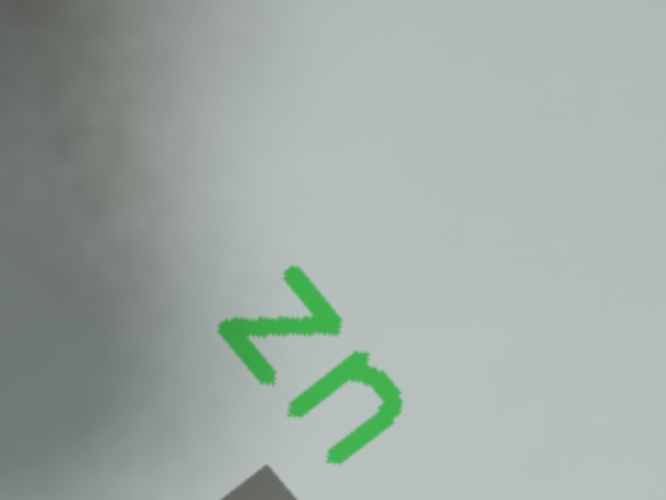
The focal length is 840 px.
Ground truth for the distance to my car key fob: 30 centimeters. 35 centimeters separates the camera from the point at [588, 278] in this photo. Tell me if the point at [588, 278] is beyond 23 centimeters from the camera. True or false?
true
